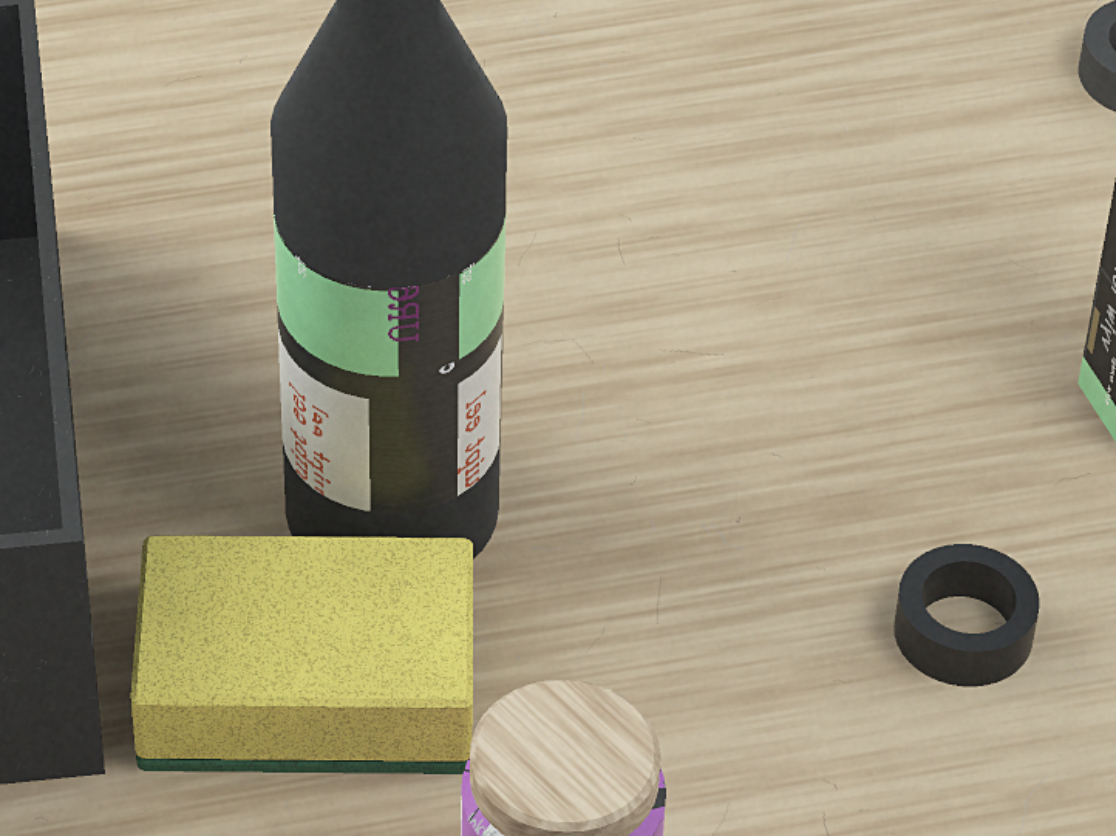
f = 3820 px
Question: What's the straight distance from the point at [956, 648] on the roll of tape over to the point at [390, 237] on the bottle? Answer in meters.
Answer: 0.25m

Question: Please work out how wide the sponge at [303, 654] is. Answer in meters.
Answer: 0.11m

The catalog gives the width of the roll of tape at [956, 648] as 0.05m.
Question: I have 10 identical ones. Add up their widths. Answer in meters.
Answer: 0.5m

